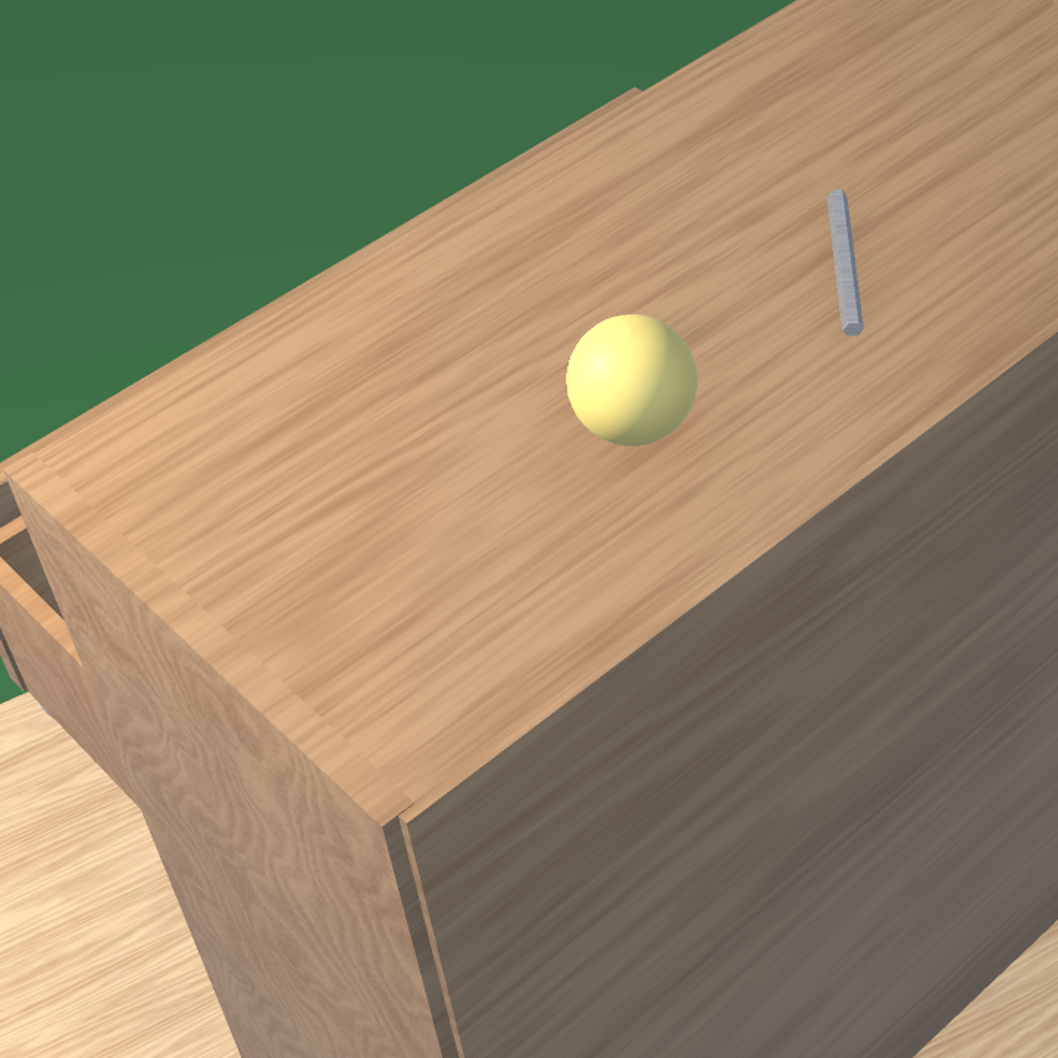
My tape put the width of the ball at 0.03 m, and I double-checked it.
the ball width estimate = 0.03 m
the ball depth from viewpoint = 0.46 m
